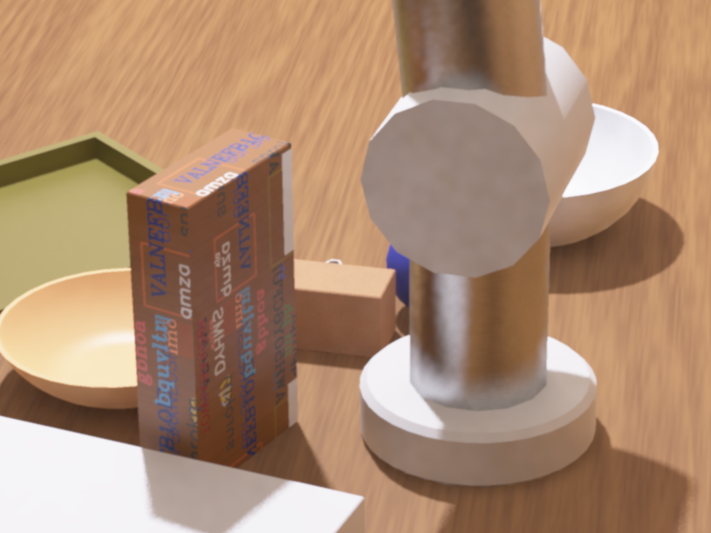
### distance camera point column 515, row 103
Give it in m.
That's 1.37 m.

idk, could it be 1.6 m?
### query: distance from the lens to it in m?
Its depth is about 1.37 m.

